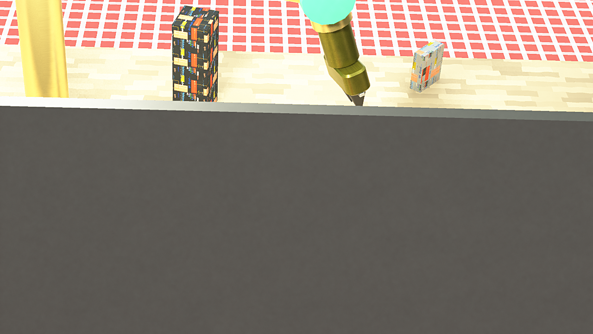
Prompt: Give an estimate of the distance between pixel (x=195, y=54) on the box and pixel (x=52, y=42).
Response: 0.4m

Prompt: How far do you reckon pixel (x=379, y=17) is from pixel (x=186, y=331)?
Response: 2.43m

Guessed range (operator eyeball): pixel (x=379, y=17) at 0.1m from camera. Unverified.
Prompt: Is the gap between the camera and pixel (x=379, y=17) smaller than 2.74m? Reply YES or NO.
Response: NO

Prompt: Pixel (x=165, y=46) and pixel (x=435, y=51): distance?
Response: 1.47m

